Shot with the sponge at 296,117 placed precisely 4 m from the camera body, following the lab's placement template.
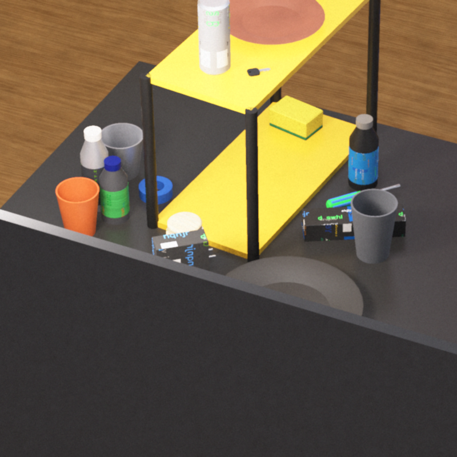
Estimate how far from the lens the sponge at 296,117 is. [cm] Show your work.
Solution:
Depth = 400.0 cm (your figure)
So the depth is 400.0 cm.
